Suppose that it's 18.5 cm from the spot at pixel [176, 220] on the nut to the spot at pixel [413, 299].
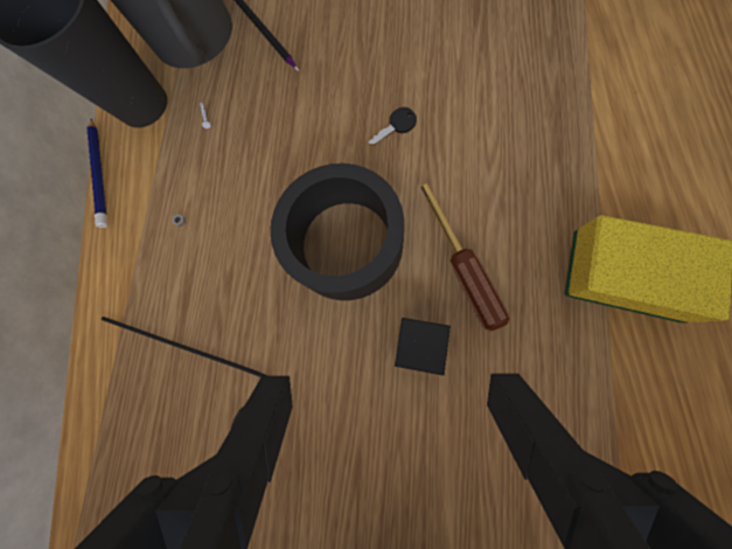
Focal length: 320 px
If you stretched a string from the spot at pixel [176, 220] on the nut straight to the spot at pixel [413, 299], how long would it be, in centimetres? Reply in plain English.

Measured in 3D, the distance from the spot at pixel [176, 220] on the nut to the spot at pixel [413, 299] is 18.5 cm.

